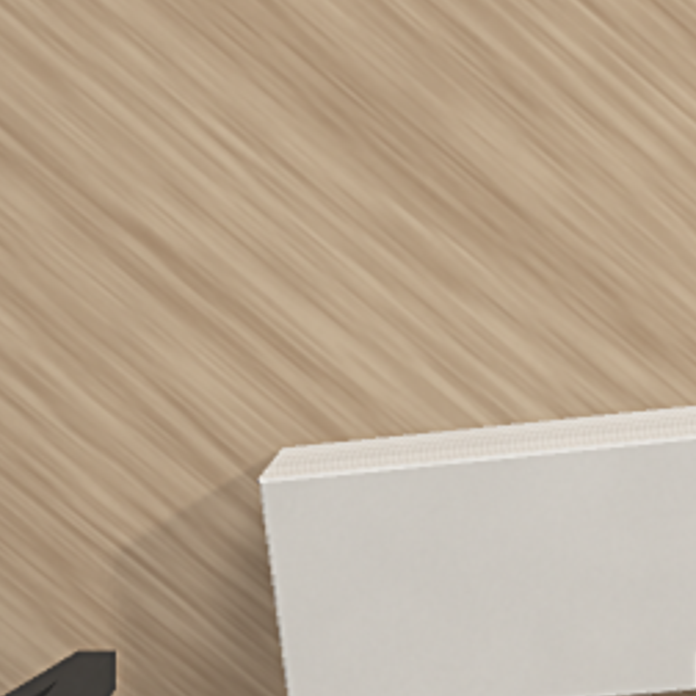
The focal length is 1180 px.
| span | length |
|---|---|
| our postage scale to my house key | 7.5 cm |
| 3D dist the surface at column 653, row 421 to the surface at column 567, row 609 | 3.6 cm |
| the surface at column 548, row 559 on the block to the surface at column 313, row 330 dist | 6 cm |
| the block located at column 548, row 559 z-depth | 19.6 cm |
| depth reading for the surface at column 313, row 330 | 21.9 cm |
